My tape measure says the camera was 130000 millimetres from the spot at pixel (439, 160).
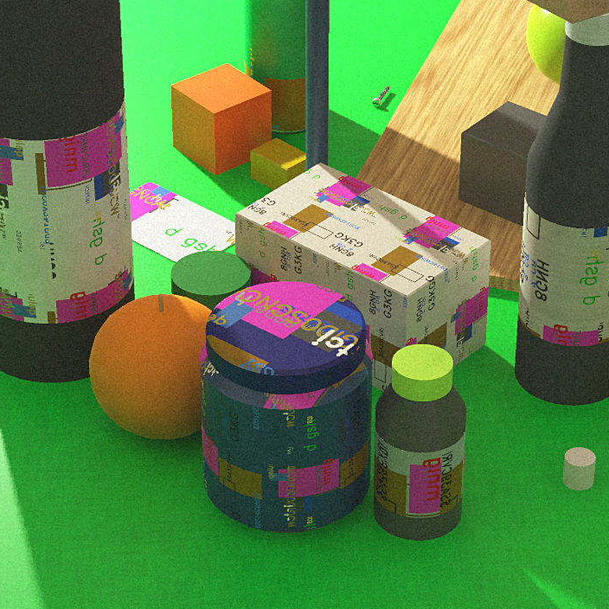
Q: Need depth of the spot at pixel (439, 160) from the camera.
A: That 130000 millimetres doesn't fit this picture. I'd estimate 1510 millimetres.
